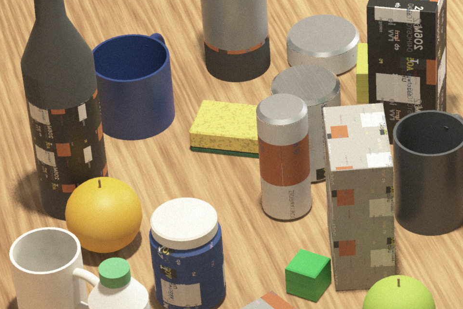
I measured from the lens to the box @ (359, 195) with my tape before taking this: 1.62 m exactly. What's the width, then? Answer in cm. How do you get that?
Depth ~ 162.0 cm (your figure)
Endpoints: (326, 198), (393, 195)
Apparent size = sqrt((393 - 326)**2 + (198 - 195)**2) = 67 px
Focal length ~ 2070 px
Physical size = depth * apparent size / focal length = 162.0 * 67 / 2070 = 5.2 cm
